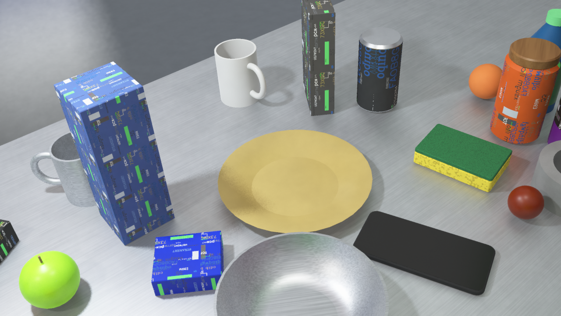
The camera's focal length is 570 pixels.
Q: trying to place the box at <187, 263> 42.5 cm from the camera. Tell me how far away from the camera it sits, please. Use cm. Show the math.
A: Physical size ≈ 8.2 cm
Opposite edges: (153, 266), (223, 259)
Size in the image = sqrt((223 - 153)^2 + (266 - 259)^2) = 70 px
Distance = focal length * physical size / size in the image = 570 * 8.2 / 70 = 66.8 cm
